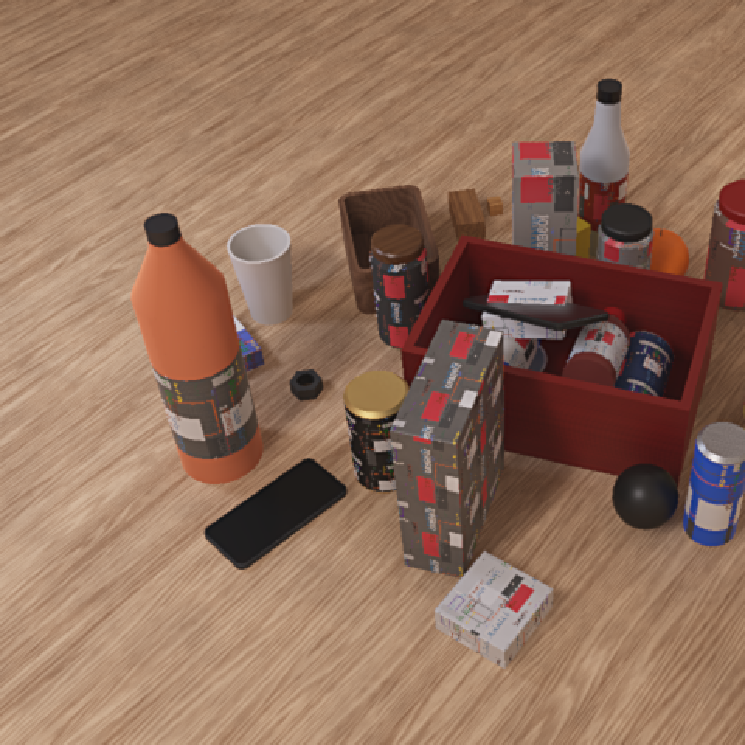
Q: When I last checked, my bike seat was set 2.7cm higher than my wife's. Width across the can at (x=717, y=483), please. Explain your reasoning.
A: Depth ≈ 109.8 cm
Endpoints: (692, 479), (743, 489)
Size in pixels = √((743 − 692)² + (489 − 479)²) = 52 px
Focal length ≈ 1160 px
True size = depth × size in pixels ÷ focal length = 109.8 × 52 ÷ 1160 = 4.9 cm
